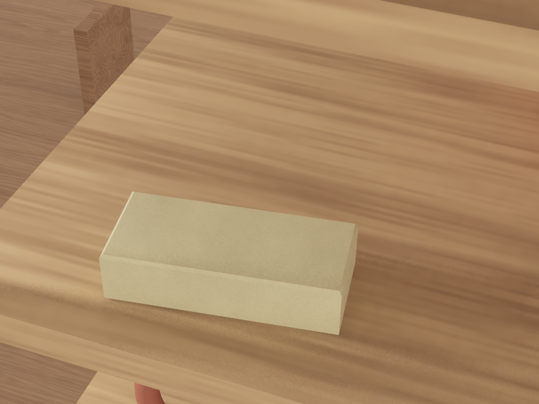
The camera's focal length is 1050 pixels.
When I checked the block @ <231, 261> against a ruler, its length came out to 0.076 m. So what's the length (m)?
0.076 m
